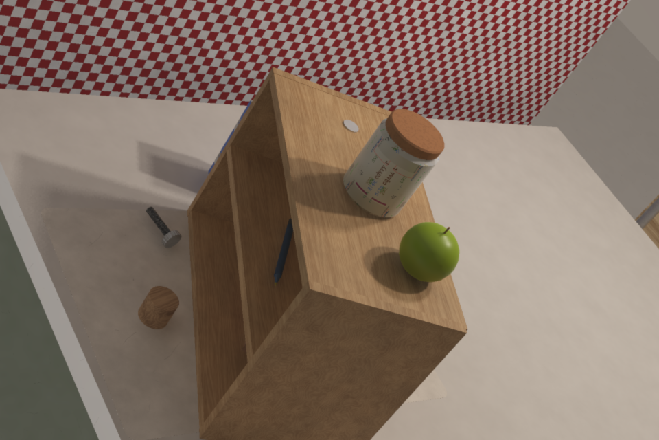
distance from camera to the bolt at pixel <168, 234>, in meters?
about 1.48 m
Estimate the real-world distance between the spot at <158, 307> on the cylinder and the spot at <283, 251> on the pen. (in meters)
about 0.18 m
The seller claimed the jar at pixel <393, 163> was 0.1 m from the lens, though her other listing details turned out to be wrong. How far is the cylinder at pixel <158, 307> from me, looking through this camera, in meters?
about 1.34 m
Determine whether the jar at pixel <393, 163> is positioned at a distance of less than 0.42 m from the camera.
no
